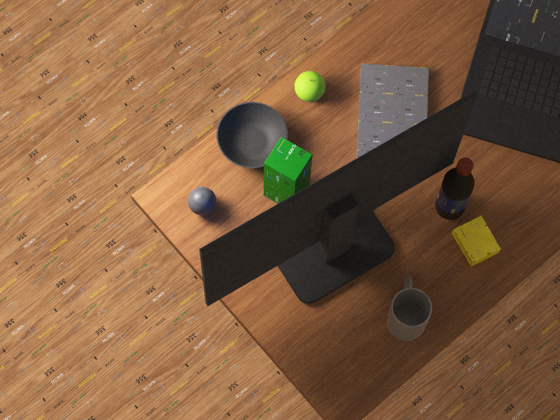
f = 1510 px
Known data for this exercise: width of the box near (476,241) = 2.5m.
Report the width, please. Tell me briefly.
That 2.5m doesn't fit this picture. I'd estimate 0.07m.
